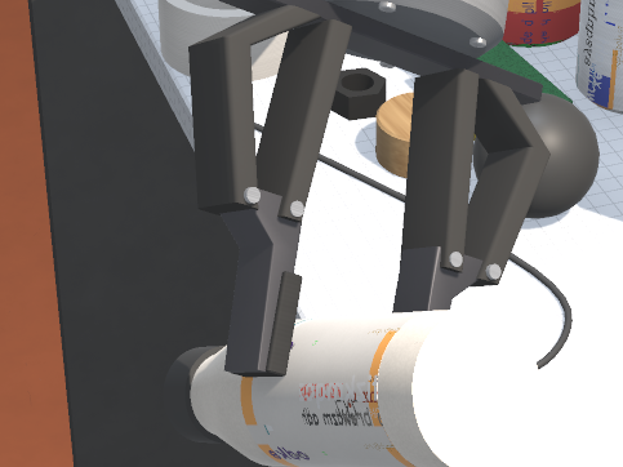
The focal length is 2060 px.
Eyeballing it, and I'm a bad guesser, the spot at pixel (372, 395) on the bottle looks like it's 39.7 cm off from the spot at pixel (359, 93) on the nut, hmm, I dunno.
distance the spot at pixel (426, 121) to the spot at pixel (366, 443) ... 11.9 cm
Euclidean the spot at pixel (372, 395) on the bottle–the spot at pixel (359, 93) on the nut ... 73.3 cm
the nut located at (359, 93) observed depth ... 126.1 cm
